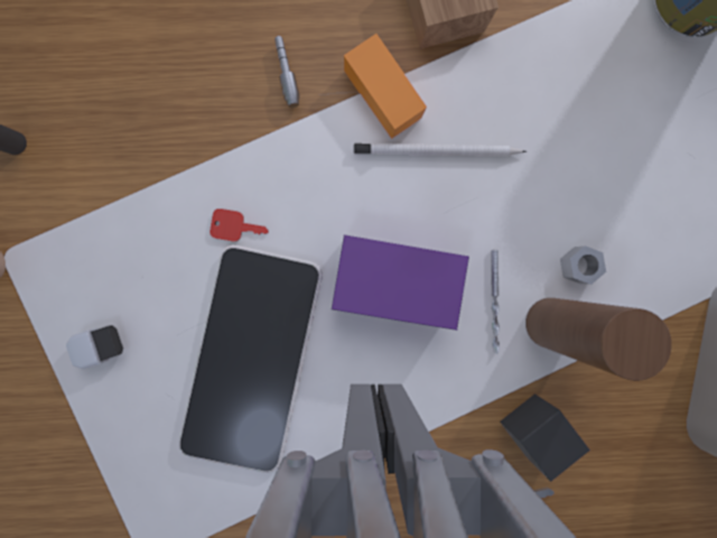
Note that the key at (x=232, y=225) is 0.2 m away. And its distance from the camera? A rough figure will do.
0.2 m
